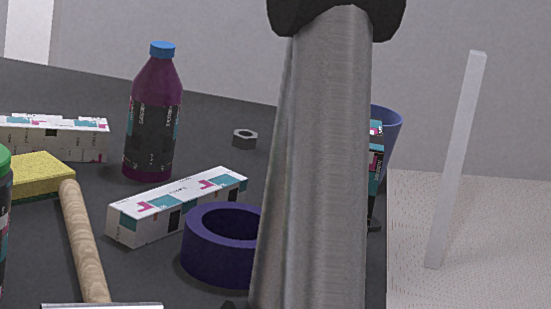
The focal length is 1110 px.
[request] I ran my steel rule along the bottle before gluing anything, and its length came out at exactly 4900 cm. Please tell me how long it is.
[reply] That 4900 cm doesn't fit this picture. I'd estimate 17.4 cm.
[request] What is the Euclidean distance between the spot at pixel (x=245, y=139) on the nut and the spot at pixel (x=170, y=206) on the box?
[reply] 29.7 cm.
